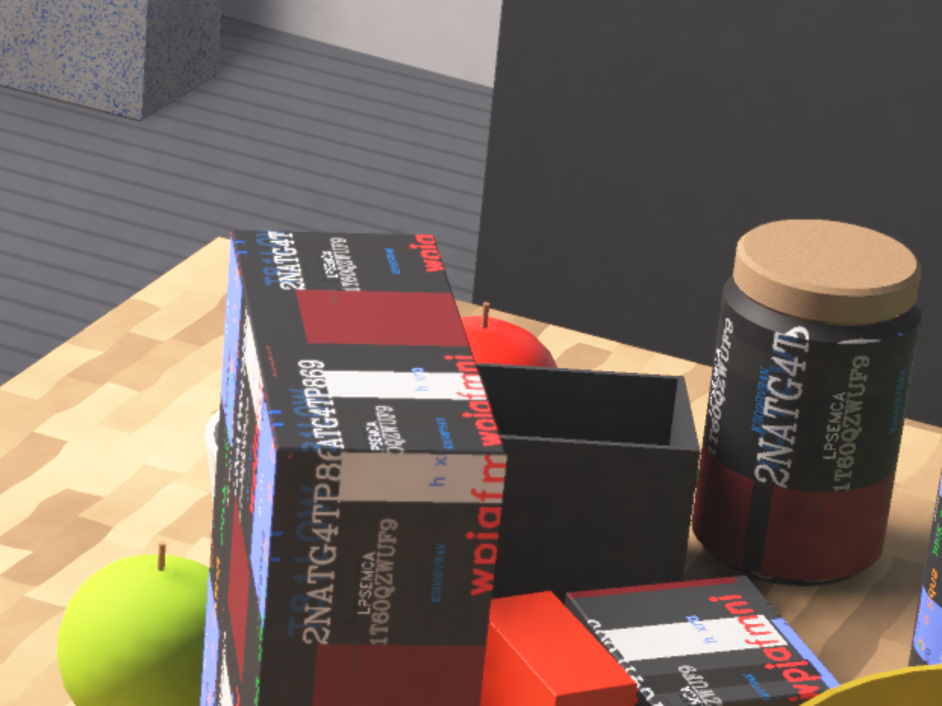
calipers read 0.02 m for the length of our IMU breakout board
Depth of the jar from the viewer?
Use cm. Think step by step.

Physical size ≈ 14.1 cm
Edge pixels: (782, 584), (833, 221)
Apparent size = √((833 − 782)² + (584 − 221)²) = 367 px
Focal length ≈ 3480 px
Distance from the camera = focal length × physical size ÷ apparent size = 3480 × 14.1 ÷ 367 = 133.7 cm
